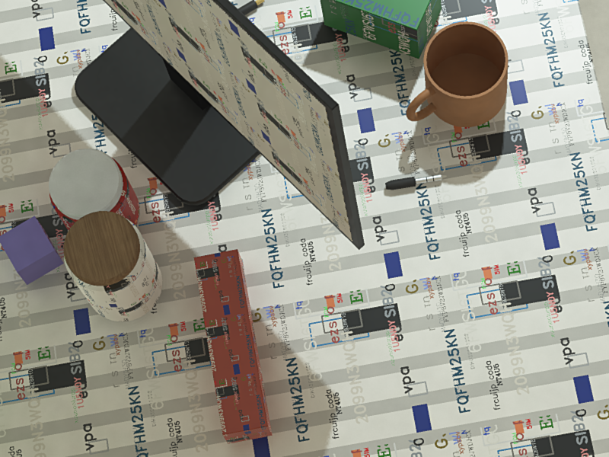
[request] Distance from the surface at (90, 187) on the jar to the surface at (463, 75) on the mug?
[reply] 1.4 feet
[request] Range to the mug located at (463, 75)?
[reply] 6.8 feet
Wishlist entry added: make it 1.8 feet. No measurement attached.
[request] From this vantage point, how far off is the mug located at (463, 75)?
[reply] 6.8 feet
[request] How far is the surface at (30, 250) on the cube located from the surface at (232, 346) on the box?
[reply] 0.8 feet
